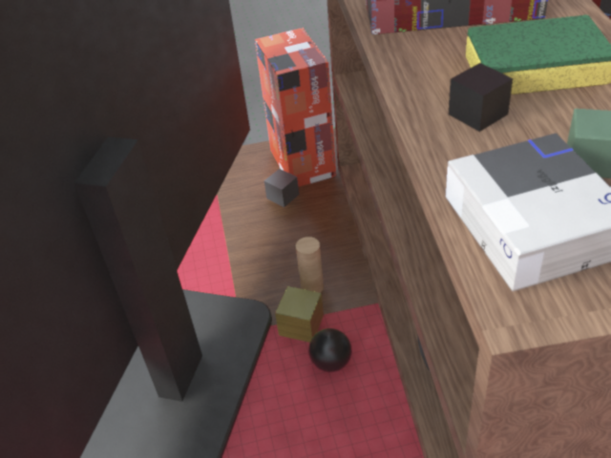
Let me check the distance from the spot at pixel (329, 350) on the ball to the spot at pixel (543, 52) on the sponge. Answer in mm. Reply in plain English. About 327 mm.
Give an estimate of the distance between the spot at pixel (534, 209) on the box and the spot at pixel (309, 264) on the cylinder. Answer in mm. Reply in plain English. Somewhere around 375 mm.
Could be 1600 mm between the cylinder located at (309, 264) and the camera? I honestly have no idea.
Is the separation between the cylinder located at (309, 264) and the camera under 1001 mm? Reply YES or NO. YES.
